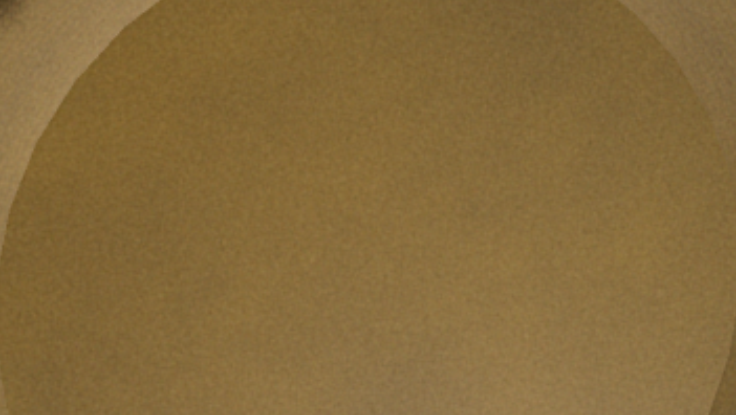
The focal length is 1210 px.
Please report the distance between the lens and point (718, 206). around 0.253 m
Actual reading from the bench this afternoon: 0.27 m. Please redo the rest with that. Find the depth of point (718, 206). 0.27 m
